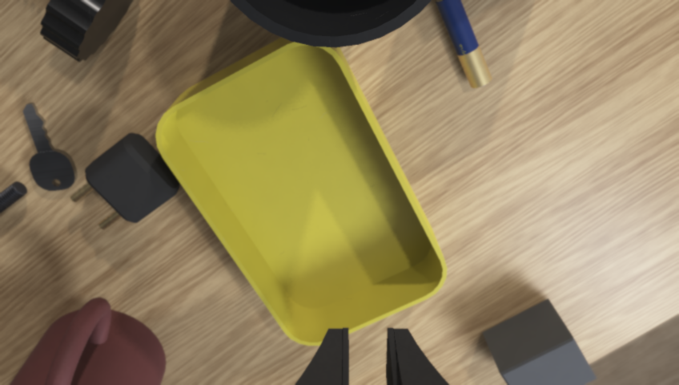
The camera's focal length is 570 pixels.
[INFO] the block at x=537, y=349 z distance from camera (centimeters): 30
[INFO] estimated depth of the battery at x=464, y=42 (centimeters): 26
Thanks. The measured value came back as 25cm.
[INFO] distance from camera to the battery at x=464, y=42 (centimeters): 25
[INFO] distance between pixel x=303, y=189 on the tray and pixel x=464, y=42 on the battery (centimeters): 10
